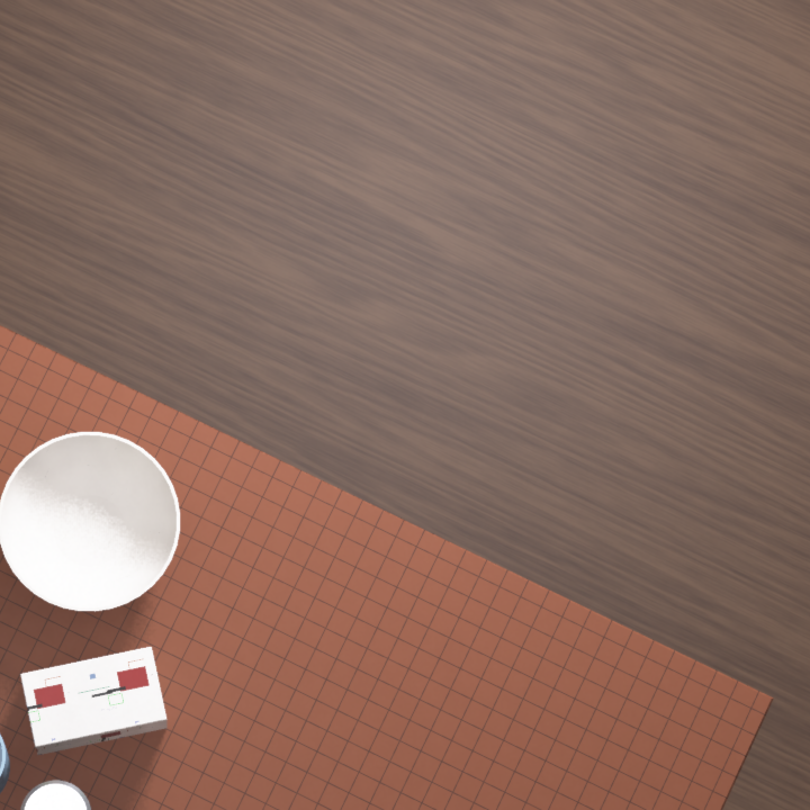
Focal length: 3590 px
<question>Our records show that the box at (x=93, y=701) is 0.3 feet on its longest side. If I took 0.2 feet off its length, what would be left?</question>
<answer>0.1 feet</answer>
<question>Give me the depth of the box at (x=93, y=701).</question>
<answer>approximately 8.1 feet</answer>
